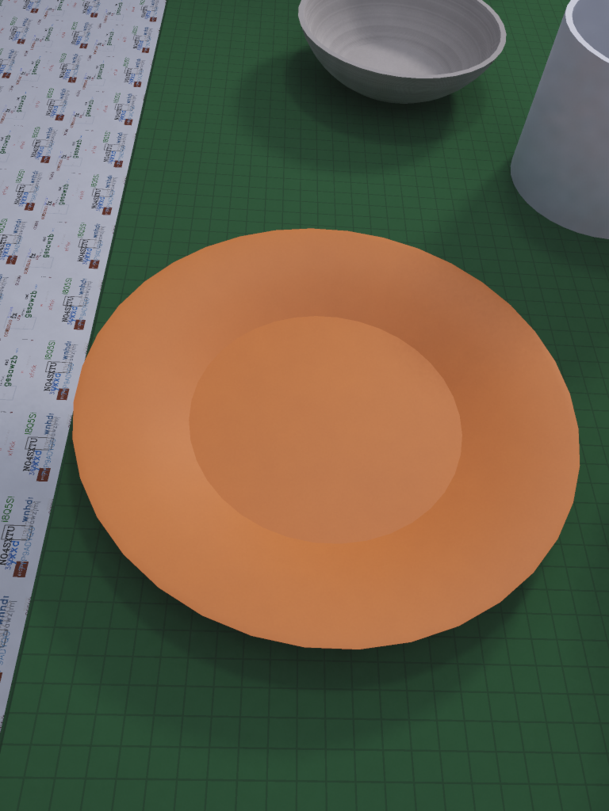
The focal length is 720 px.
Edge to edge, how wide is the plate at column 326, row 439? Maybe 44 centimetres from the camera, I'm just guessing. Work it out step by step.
Depth: about 26.0 cm
Edges: (77, 384), (574, 492)
Size in pixels = sqrt((574 - 77)^2 + (492 - 384)^2) = 509 px
Physical size = depth * size in pixels / focal length = 26.0 * 509 / 720 = 18.4 cm
